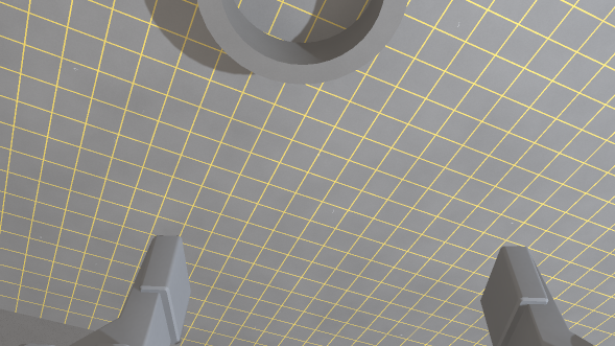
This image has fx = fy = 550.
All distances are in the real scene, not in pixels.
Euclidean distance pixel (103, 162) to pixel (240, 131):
3.7 inches
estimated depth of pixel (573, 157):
13.8 inches
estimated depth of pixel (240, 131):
13.2 inches
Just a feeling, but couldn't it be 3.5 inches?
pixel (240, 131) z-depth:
13.2 inches
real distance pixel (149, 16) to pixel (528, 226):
11.3 inches
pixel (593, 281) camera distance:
17 inches
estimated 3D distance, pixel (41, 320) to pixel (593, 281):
66.2 inches
